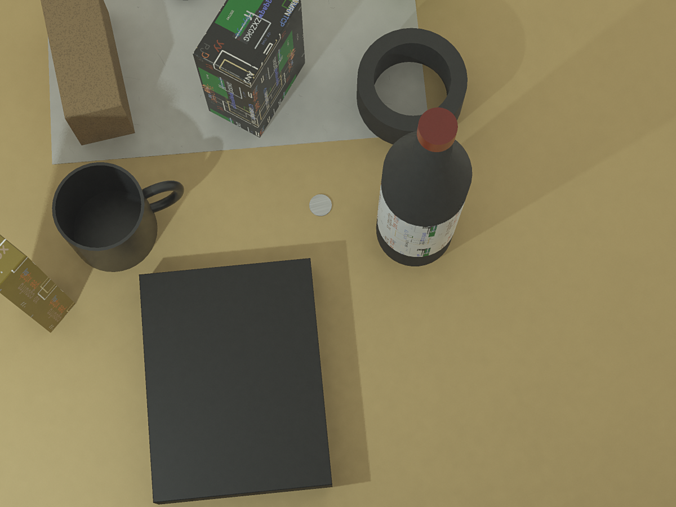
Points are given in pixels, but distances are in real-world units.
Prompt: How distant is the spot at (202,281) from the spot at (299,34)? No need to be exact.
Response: 0.25m.

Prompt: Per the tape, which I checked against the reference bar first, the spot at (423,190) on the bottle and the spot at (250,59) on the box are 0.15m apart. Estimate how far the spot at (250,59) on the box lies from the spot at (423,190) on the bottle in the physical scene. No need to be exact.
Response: 0.15m.

